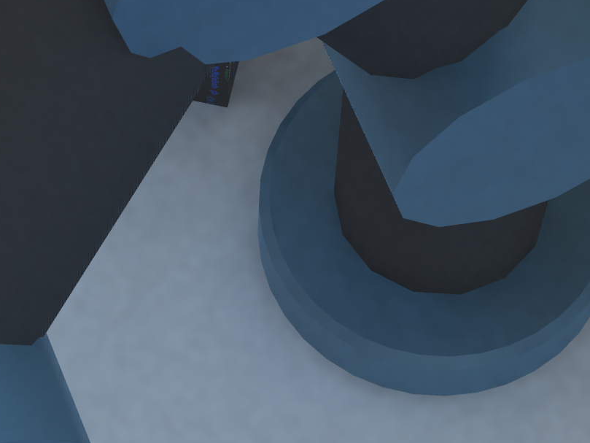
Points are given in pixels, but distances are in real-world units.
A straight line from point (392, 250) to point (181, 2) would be 337 millimetres long.
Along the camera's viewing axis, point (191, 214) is 1295 millimetres out.
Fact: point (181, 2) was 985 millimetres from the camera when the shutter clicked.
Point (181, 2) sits 985 millimetres from the camera.
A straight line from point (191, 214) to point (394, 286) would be 108 millimetres long.
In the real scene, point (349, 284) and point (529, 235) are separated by 80 millimetres, point to point.
